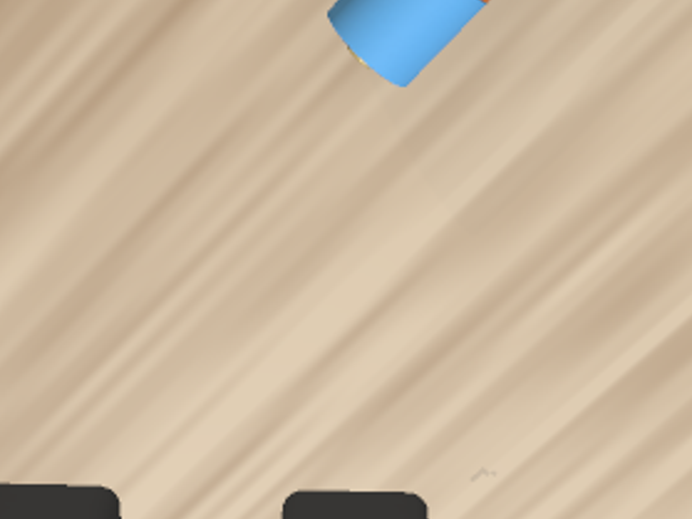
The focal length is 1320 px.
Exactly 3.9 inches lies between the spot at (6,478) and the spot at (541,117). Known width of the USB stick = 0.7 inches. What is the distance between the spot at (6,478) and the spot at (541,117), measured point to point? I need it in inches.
3.9 inches.
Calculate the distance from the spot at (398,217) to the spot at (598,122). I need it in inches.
Approx. 1.2 inches.
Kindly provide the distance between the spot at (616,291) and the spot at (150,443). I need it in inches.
Approx. 2.9 inches.
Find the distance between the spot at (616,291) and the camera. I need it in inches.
Approx. 7.5 inches.
